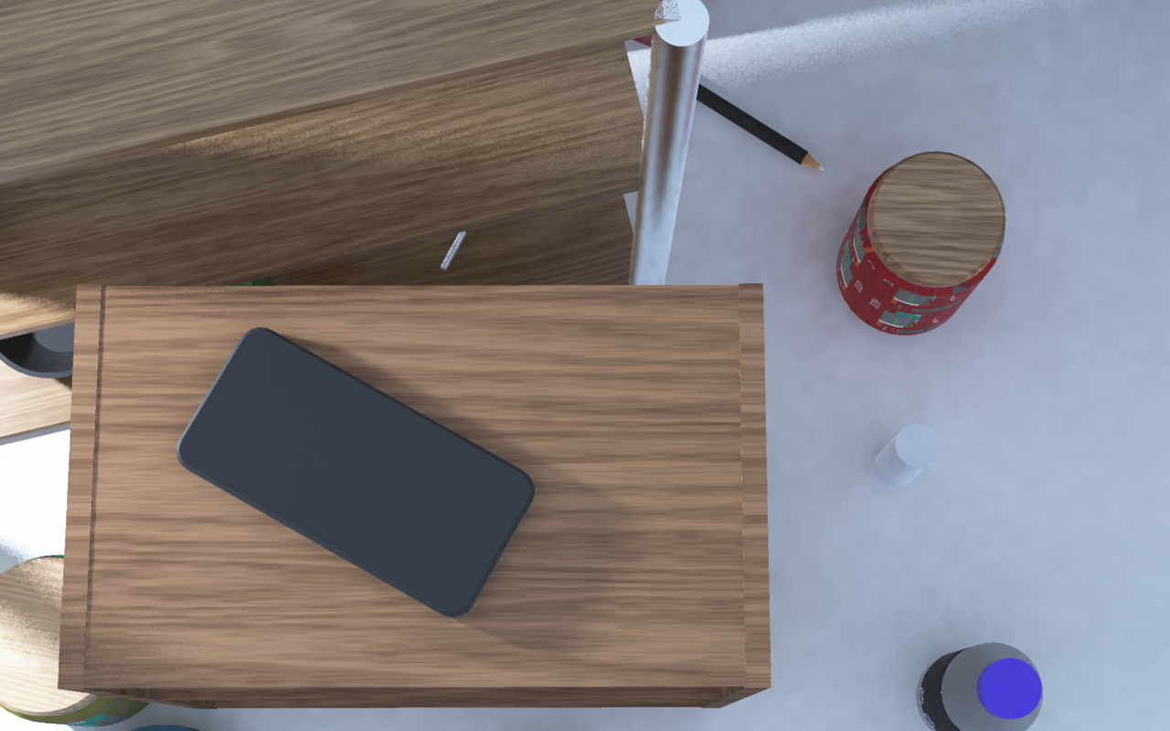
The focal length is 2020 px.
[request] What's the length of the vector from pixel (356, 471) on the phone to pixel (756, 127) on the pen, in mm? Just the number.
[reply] 446
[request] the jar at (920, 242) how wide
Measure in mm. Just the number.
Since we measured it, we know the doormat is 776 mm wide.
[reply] 75
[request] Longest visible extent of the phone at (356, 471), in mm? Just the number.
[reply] 141
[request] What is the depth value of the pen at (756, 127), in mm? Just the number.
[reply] 1196
